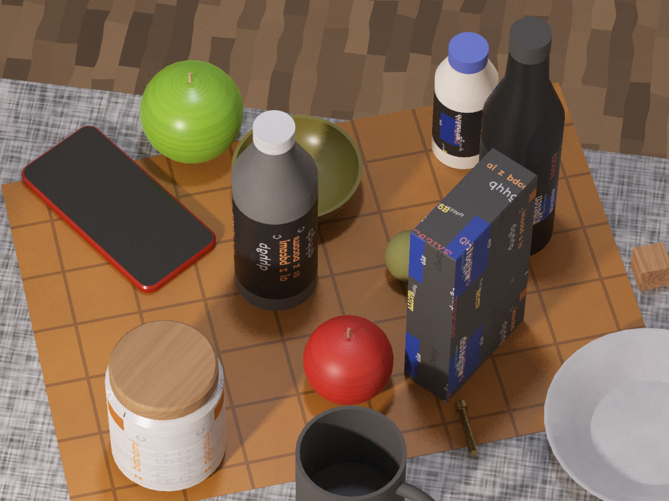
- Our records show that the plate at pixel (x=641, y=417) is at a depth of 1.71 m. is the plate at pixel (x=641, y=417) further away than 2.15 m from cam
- no
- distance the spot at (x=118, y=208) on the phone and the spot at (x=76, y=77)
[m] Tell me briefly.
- Straight line: 0.72 m.
